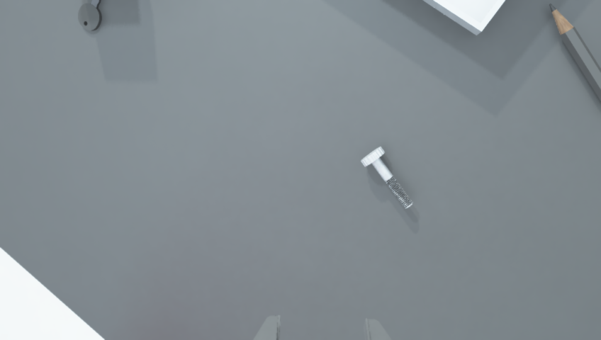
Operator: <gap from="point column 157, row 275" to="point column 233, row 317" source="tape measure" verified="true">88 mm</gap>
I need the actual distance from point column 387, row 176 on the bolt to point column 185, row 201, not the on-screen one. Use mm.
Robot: 191 mm
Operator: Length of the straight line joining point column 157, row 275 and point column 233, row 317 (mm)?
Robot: 88 mm
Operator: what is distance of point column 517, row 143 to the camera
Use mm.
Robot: 314 mm
